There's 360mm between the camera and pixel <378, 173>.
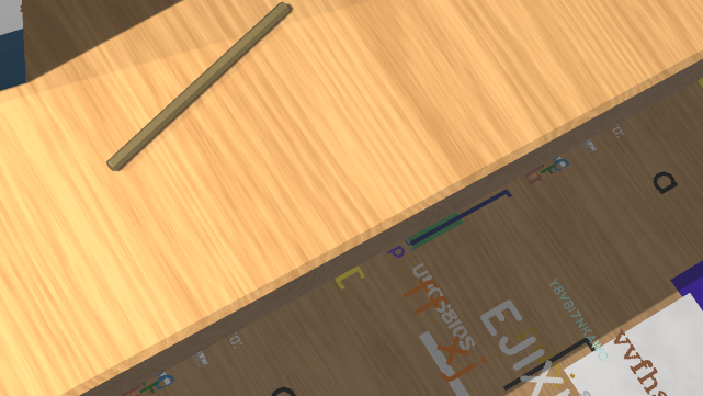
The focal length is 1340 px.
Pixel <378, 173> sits 360mm from the camera.
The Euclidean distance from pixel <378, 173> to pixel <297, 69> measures 37mm.
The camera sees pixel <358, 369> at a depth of 984mm.
